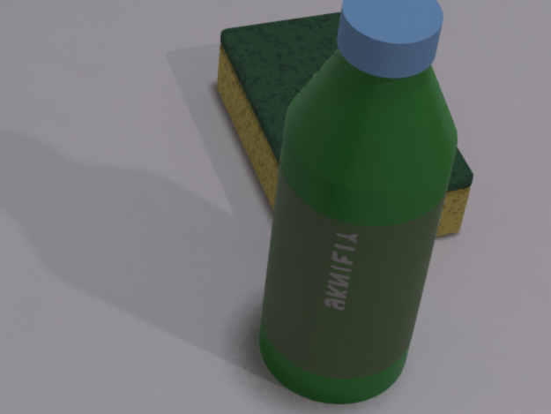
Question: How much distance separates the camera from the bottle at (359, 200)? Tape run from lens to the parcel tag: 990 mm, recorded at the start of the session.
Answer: Approx. 440 mm.

